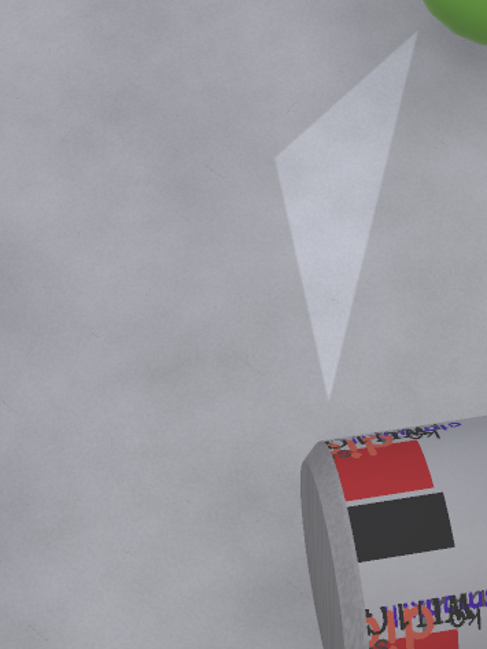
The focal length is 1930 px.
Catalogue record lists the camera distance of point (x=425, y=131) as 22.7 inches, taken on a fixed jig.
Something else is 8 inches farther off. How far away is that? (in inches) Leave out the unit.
30.7
